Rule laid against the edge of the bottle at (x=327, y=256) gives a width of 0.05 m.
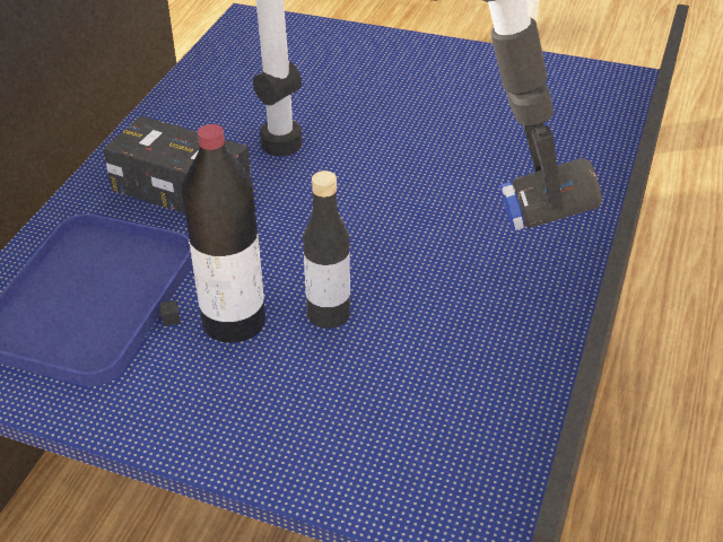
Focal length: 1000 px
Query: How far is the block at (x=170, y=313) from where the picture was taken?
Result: Along the camera's viewing axis, the block at (x=170, y=313) is 1.21 m out.
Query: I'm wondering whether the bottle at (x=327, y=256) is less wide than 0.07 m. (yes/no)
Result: Yes
